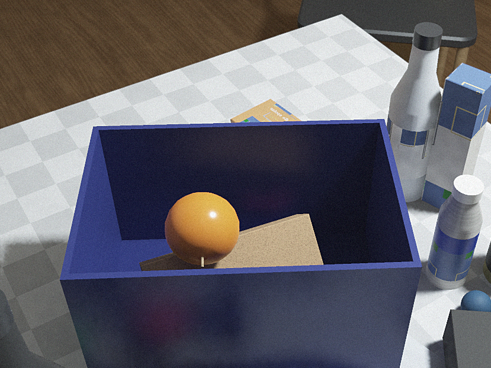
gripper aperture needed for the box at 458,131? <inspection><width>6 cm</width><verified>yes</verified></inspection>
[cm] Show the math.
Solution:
Actual span ≈ 6.0 cm, as given
There's nothing to calculate: the width is 6.0 cm.
